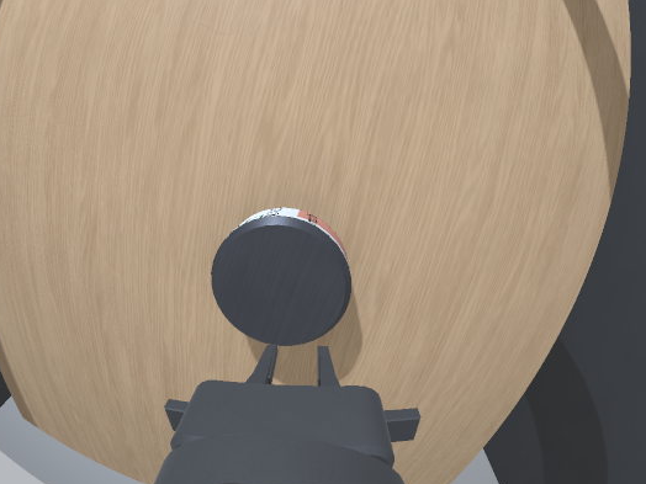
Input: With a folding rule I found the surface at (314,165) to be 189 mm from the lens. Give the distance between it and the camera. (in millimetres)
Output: 189 mm.
